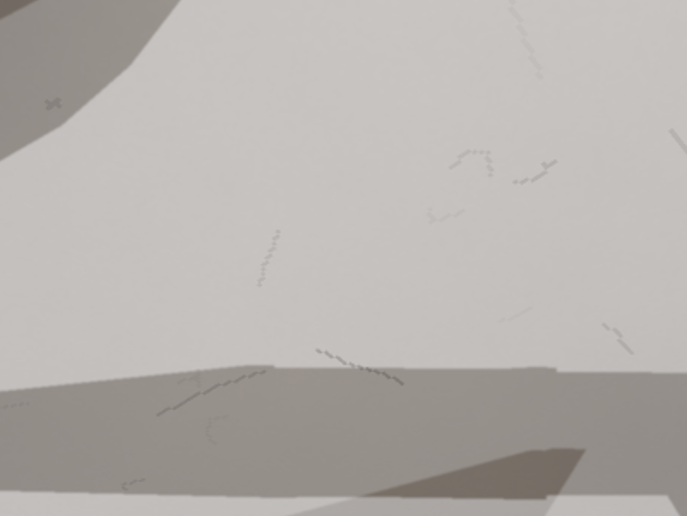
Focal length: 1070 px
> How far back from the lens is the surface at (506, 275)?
4.4 in
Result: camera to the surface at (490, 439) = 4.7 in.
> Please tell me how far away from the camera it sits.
4.7 in
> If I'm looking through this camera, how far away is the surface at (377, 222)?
3.9 in
